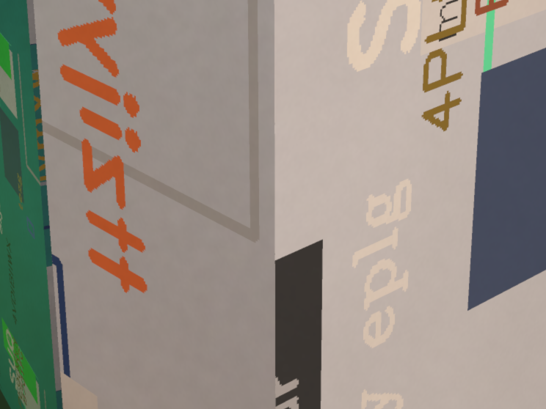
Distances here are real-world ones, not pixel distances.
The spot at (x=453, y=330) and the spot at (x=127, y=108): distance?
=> 6.2 centimetres
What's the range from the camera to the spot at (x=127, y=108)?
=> 23.4 centimetres
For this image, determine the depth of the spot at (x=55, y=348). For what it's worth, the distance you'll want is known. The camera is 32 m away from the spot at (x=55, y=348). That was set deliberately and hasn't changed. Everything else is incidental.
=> 32 m can't be right. It looks like about 32.5 centimetres.
